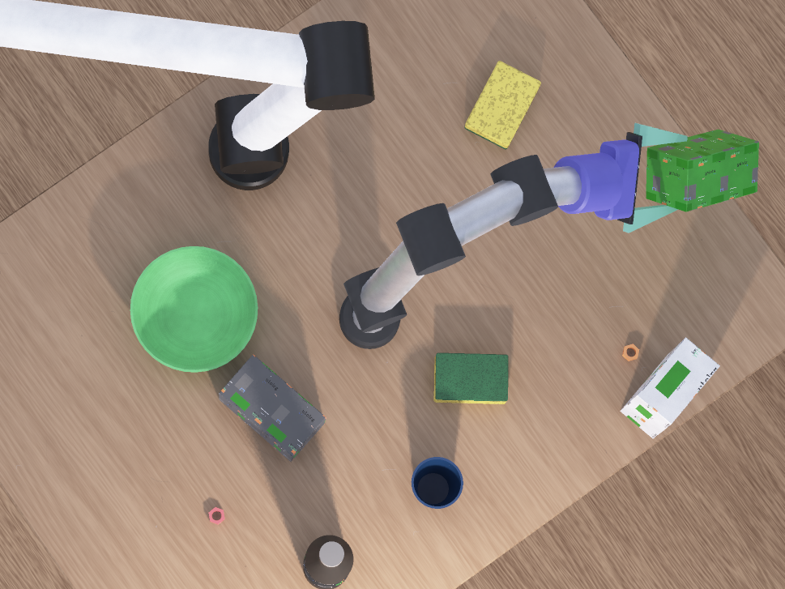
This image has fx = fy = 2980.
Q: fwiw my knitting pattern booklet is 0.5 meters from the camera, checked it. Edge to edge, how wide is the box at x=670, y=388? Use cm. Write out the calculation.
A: Distance ~ 370.8 cm
Opposite edges: (652, 373), (688, 404)
Apparent size = sqrt((688 - 652)**2 + (404 - 373)**2) = 48 px
Actual size = distance * apparent size / focal length = 370.8 * 48 / 2980 = 6.0 cm
